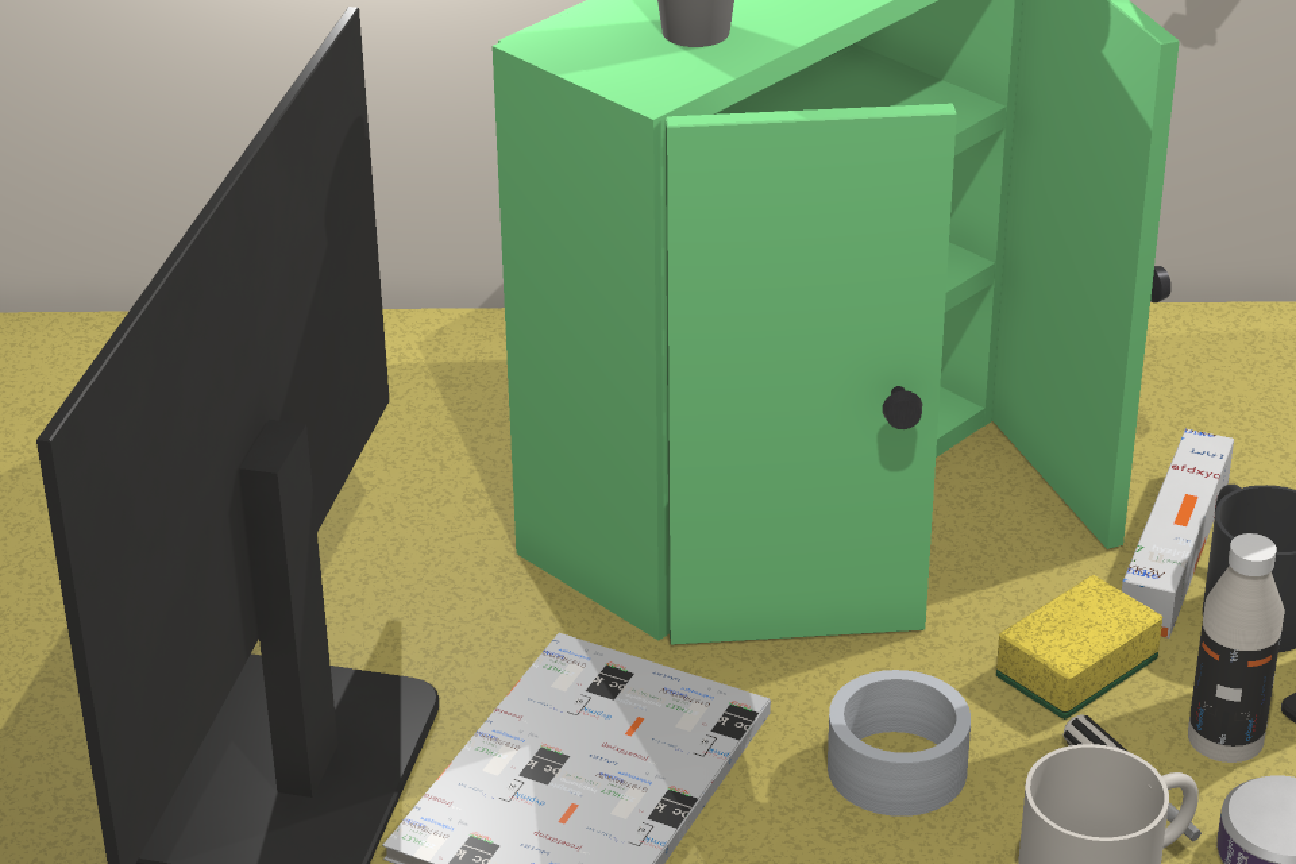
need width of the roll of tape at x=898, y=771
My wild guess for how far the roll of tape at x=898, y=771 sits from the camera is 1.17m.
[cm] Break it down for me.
Distance from the camera ≈ 184.5 cm
Endpoints: (829, 740), (968, 745)
Size in pixels = √((968 - 829)² + (745 - 740)²) = 139 px
Focal length ≈ 2750 px
Real size = distance from the camera × size in pixels / focal length = 184.5 × 139 / 2750 = 9.3 cm
